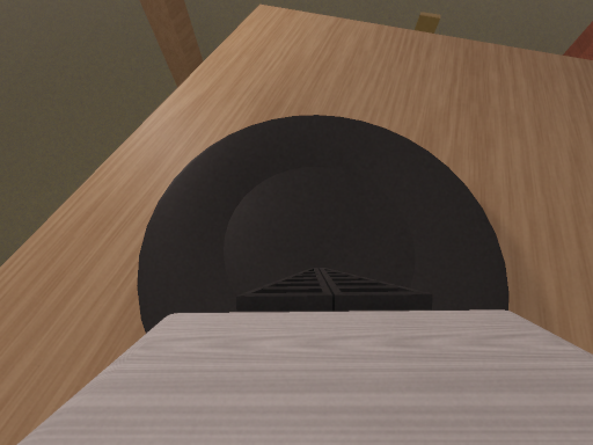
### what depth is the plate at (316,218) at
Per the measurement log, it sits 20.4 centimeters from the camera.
20.4 centimeters.

